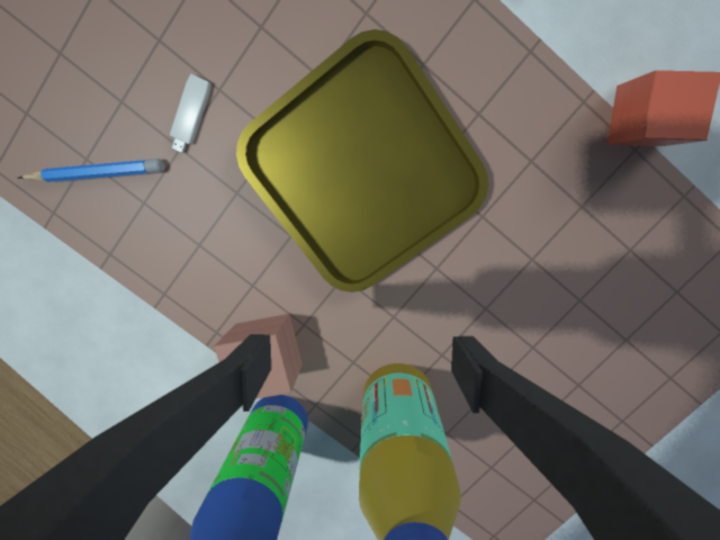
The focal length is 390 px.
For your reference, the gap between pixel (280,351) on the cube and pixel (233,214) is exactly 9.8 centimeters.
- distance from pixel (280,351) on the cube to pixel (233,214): 9.8 centimeters
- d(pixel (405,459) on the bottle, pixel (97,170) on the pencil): 25.5 centimeters
